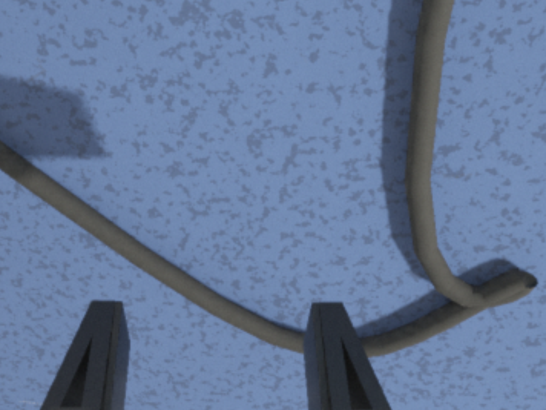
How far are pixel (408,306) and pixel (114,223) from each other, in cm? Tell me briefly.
It's about 8.3 centimeters.
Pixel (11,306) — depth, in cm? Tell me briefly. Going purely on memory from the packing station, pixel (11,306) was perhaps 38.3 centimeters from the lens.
Somewhere near 21 centimeters.
